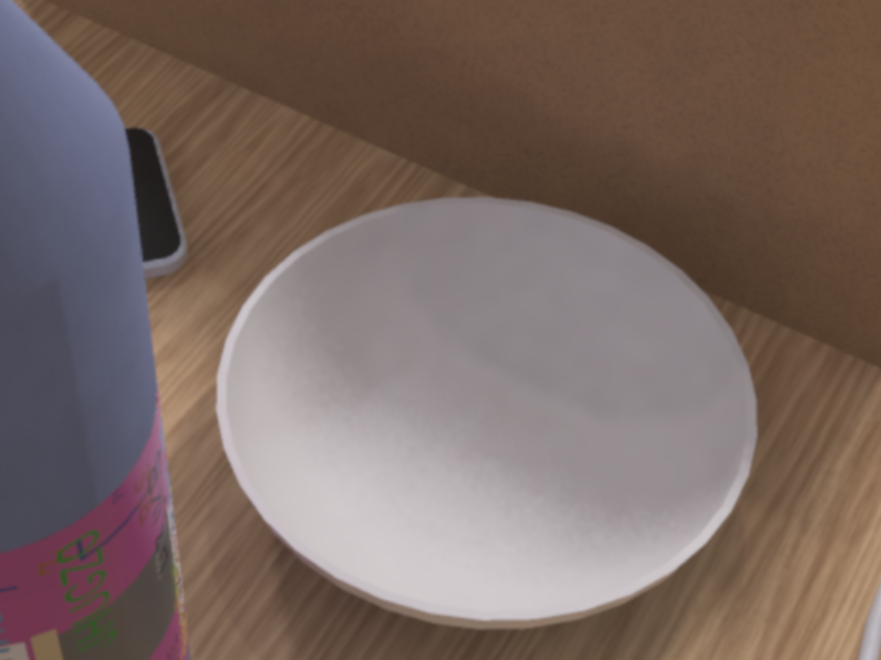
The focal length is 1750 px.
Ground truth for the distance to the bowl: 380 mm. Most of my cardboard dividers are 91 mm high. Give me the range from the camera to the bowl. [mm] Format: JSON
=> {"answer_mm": 380}
